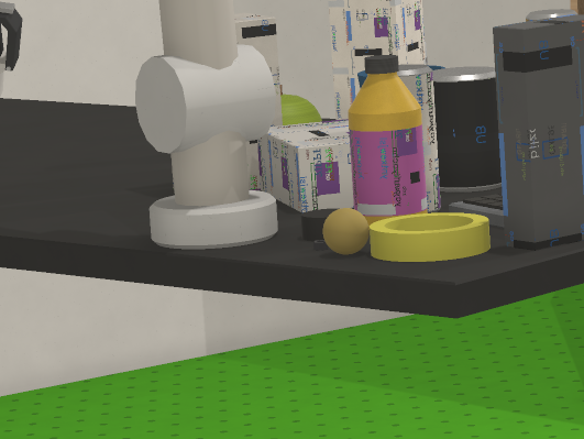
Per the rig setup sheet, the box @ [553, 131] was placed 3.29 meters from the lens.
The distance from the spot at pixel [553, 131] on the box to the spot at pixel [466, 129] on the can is 0.36 meters.
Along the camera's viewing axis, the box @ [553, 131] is 3.29 meters out.
